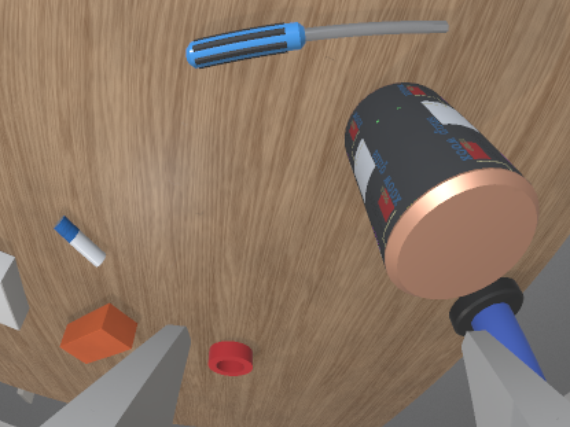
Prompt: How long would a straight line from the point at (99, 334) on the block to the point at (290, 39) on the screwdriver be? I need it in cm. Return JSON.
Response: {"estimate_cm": 30.9}

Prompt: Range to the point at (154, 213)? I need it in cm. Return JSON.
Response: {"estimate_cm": 25}

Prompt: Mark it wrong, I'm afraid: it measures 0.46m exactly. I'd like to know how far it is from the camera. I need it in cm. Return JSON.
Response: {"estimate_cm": 46}

